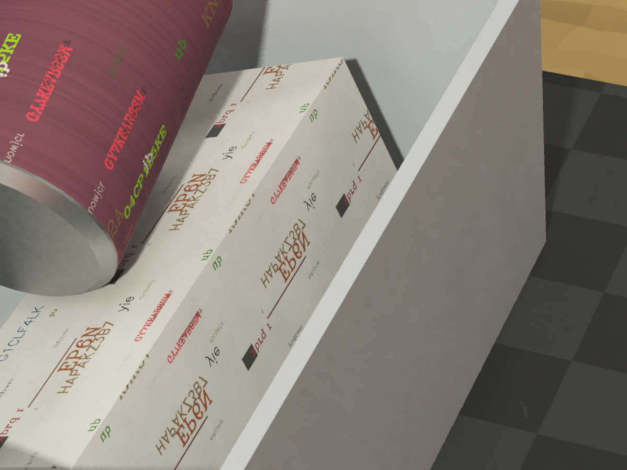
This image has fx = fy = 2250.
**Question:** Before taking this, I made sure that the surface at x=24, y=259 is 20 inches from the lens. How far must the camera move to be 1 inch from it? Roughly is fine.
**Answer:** 19 inches

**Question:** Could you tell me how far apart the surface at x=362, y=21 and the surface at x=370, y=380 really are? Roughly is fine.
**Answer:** 5 inches

